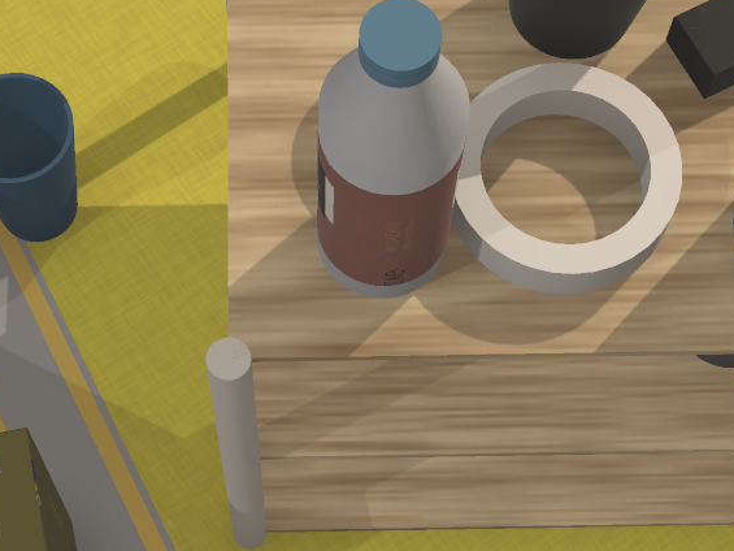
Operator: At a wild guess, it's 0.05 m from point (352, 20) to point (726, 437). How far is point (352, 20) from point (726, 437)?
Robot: 0.296 m
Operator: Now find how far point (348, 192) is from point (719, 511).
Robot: 0.468 m
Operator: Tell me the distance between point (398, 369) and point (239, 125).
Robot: 0.185 m
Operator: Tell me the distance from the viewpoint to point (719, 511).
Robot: 1.119 m
